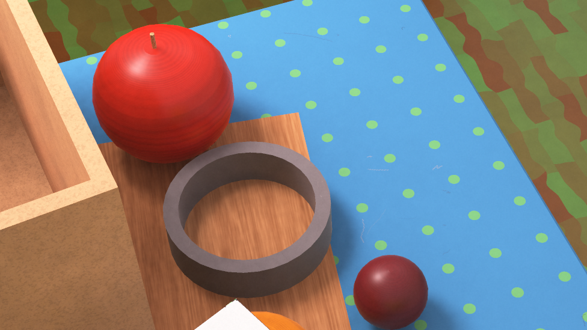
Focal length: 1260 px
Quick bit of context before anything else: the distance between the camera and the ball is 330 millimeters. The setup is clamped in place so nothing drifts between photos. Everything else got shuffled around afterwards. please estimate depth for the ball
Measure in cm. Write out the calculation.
Depth ≈ 33.0 cm (as stated)
Answer: 33.0 cm
